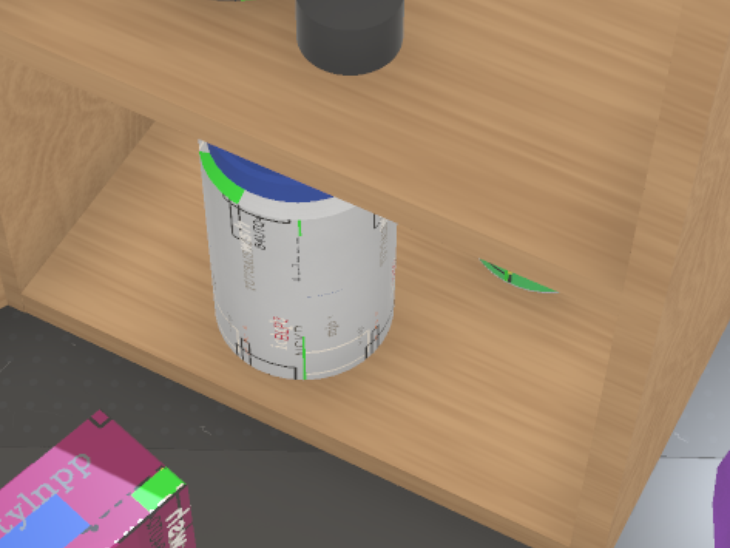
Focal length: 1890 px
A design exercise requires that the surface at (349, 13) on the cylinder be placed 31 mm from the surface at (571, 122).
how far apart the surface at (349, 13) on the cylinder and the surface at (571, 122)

90 mm

